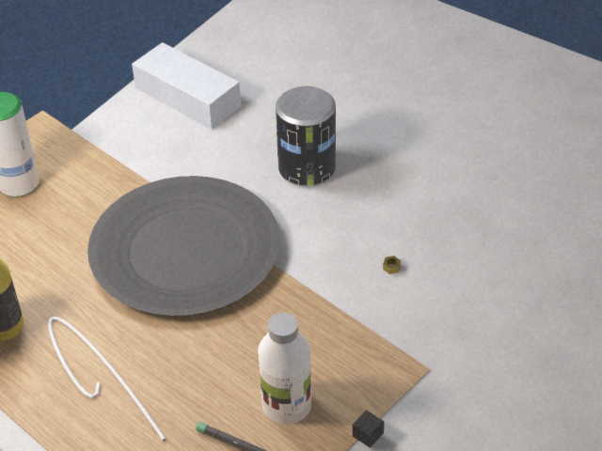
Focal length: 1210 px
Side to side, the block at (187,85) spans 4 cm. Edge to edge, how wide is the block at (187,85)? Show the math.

Real size = 4.0 cm (from the question)
No estimate is needed, so the answer is 4.0 cm.
